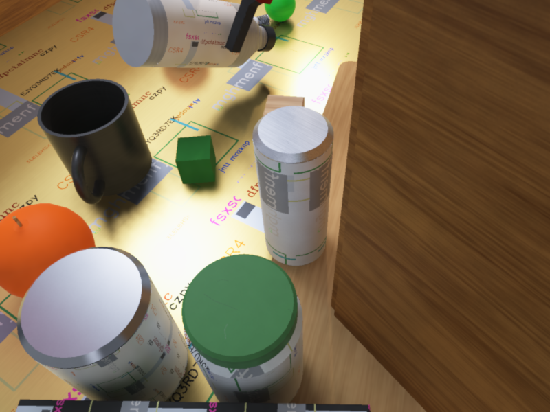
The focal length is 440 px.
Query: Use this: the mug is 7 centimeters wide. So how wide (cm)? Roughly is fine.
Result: 7 centimeters
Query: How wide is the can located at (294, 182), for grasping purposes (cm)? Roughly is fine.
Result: 5 centimeters
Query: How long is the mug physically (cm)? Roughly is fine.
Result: 10 centimeters
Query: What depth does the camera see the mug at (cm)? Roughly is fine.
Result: 36 centimeters
